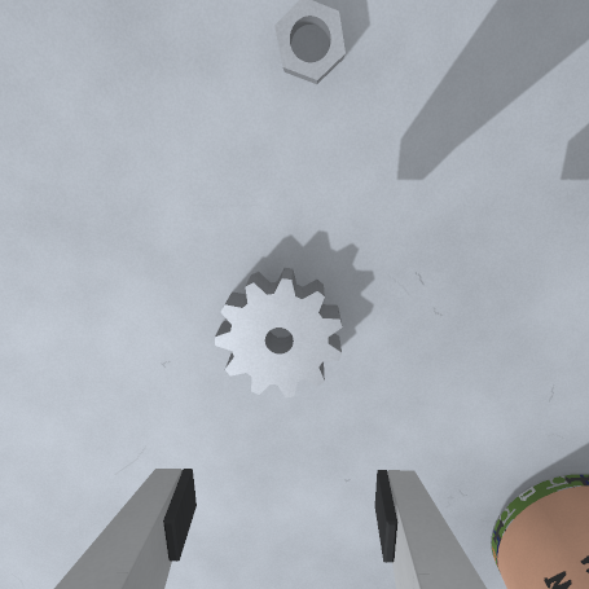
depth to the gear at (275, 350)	17.1 centimeters.
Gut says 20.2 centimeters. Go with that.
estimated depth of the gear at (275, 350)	17.1 centimeters.
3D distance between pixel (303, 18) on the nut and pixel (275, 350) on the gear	10.5 centimeters.
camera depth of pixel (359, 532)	20.9 centimeters.
